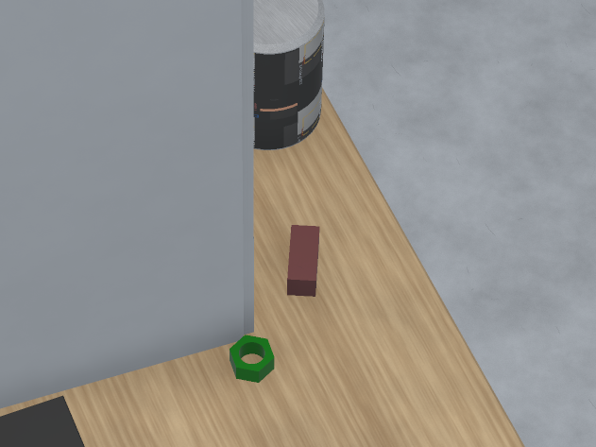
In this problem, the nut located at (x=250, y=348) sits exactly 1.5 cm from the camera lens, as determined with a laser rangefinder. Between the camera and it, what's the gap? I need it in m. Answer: That 1.5 cm doesn't fit this picture. I'd estimate 1.53m.
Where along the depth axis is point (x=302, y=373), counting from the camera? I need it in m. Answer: 1.52m
